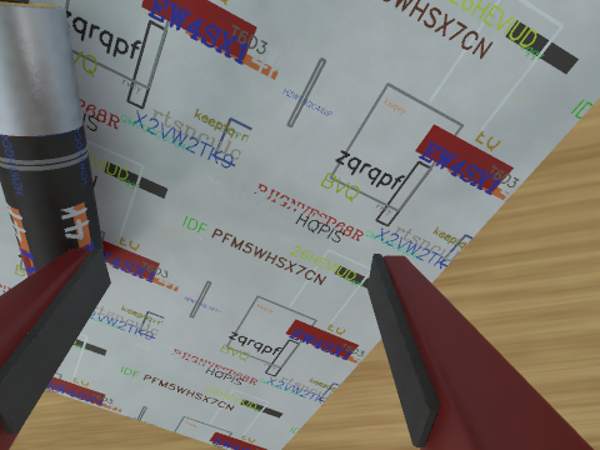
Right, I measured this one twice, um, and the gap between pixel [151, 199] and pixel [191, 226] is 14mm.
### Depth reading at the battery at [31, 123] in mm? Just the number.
76

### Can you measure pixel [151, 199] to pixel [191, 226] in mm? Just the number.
14

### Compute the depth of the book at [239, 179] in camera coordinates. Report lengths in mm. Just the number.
103

